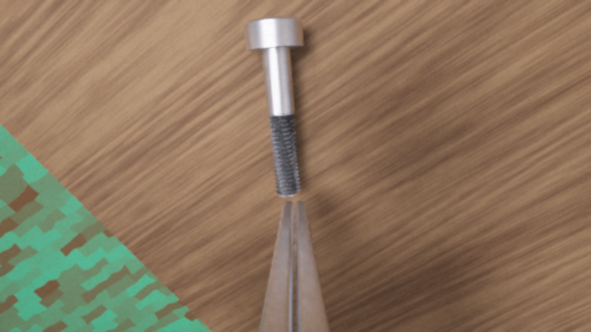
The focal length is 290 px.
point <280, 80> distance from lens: 11.4 cm.
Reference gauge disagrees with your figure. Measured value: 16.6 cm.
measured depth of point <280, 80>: 16.6 cm.
